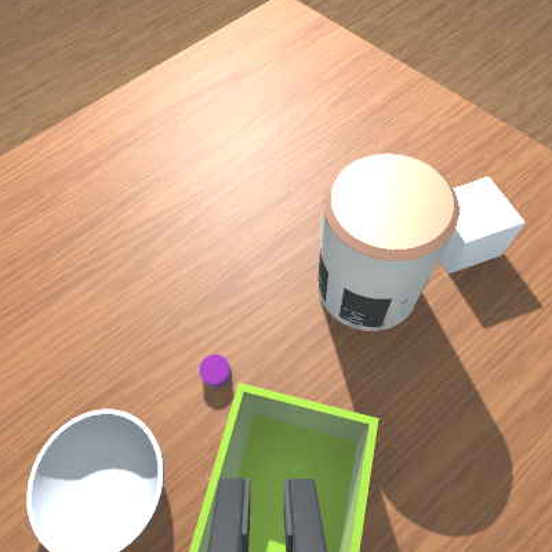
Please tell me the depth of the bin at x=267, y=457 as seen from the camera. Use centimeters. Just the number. 29.3
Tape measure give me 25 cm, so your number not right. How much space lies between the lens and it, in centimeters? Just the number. 25
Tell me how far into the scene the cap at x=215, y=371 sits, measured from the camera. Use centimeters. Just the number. 26.5
